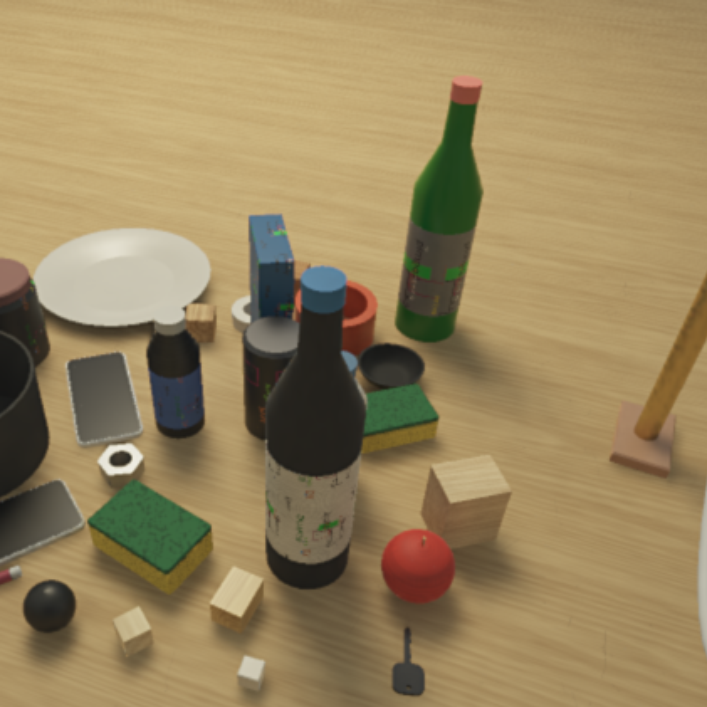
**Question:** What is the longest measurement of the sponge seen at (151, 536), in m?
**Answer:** 0.1 m

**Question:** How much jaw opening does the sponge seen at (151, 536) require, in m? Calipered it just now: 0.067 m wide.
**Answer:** 0.067 m

